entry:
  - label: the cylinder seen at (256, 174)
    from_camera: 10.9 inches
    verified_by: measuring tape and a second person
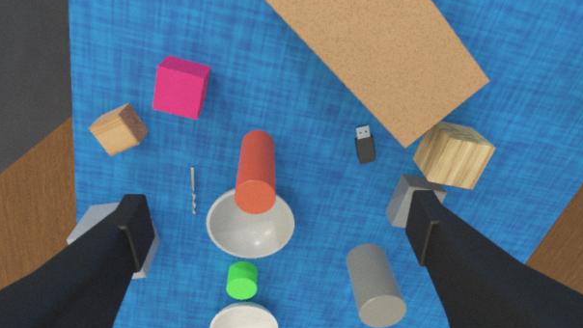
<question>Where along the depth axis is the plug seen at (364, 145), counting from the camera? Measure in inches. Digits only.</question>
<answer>13.9</answer>
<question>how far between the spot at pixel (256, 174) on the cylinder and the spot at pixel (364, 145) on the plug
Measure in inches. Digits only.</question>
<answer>4.9</answer>
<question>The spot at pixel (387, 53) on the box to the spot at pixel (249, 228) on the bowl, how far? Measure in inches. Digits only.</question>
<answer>9</answer>
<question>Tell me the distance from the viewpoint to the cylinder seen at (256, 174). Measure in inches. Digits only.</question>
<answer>10.9</answer>
